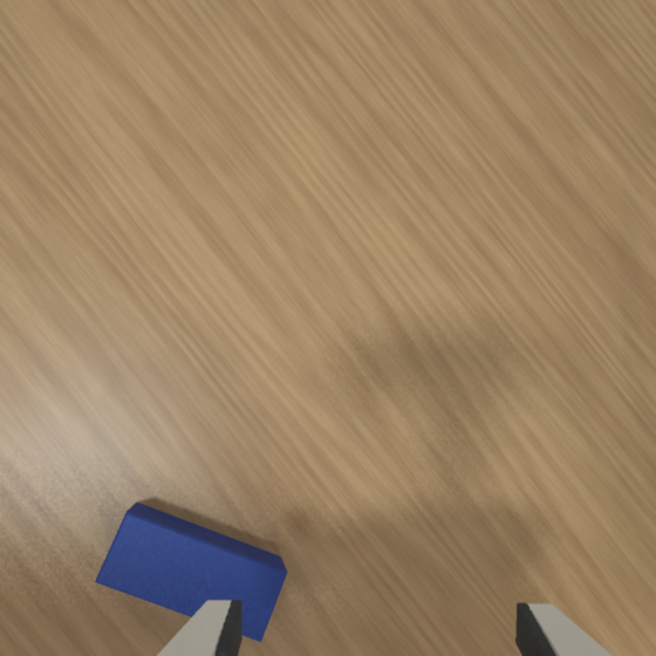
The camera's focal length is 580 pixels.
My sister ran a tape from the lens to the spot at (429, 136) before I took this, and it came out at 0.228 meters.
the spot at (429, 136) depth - 0.228 meters
